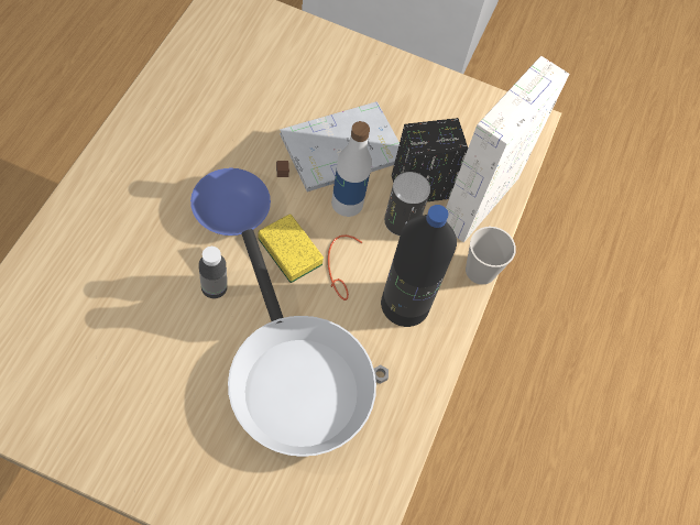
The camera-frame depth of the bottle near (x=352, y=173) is 4.9 ft.
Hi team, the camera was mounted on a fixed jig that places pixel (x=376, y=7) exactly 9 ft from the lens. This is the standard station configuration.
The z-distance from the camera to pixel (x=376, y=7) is 9 ft.
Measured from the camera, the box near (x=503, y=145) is 4.4 ft away.
